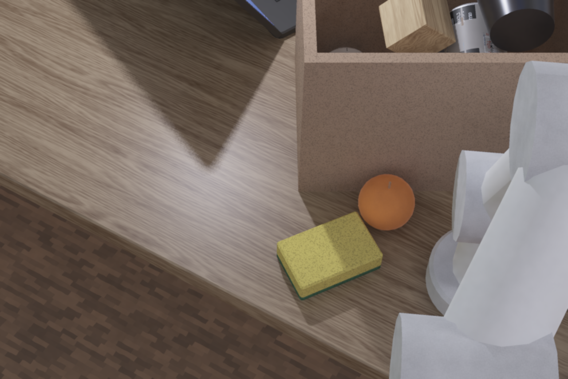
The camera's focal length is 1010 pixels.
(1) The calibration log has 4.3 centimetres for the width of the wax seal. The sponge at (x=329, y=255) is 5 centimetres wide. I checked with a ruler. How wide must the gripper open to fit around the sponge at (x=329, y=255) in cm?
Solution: 5 cm
